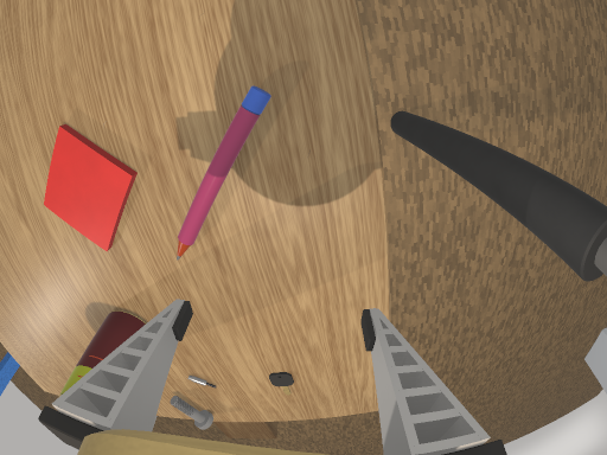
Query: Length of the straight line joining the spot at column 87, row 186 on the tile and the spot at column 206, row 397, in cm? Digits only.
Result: 30.8
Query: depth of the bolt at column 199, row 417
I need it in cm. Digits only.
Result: 34.2
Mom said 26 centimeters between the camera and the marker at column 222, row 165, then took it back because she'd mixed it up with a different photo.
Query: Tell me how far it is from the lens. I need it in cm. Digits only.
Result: 18.5
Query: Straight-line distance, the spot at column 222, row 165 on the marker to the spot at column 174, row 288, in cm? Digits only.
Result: 13.5
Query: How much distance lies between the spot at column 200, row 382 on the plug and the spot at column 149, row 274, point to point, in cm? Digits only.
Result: 16.4
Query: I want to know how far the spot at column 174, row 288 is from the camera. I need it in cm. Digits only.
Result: 25.2
